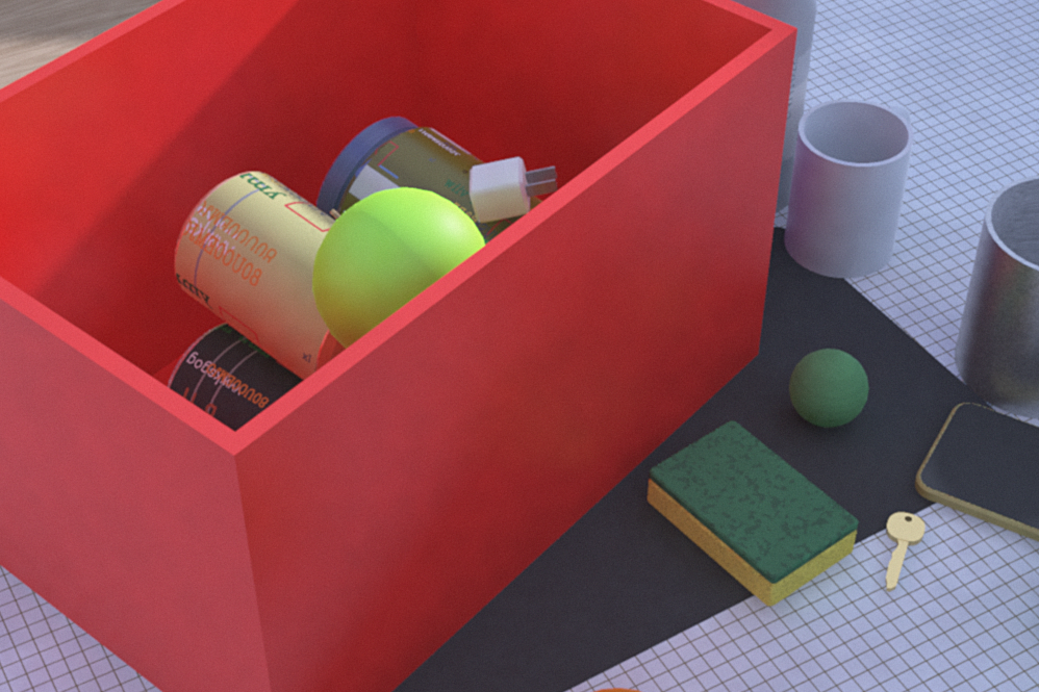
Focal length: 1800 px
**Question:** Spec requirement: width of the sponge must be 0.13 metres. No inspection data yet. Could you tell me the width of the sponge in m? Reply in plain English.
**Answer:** About 0.06 metres across.

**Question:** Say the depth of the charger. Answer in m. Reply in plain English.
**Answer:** It's 0.9 metres away.

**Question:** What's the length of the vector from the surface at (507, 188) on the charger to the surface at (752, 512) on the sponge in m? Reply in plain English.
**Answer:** Roughly 0.21 metres.

